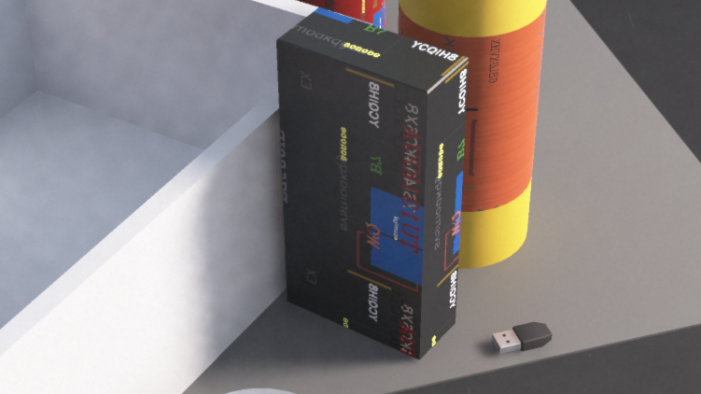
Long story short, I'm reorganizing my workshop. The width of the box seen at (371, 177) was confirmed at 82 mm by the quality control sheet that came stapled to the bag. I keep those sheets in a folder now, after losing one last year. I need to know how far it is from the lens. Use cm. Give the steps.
True span = 8.2 cm (from the question)
Edges: (282, 179), (461, 188)
Apparent span = √((461 - 282)² + (188 - 179)²) = 179 px
Focal length ≈ 1670 px
Depth = focal length · true span / apparent span = 1670 · 8.2 / 179 = 76.5 cm
